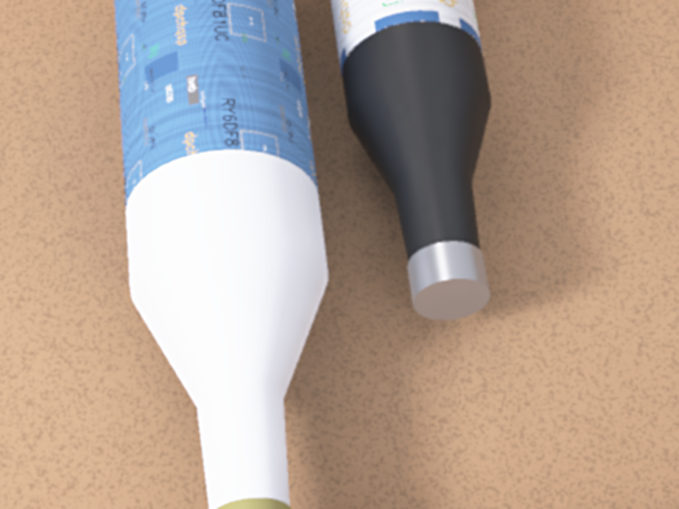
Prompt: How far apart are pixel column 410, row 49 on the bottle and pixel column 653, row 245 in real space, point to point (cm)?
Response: 13

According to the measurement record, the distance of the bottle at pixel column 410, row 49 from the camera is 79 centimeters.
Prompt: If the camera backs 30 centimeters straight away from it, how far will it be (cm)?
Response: 109

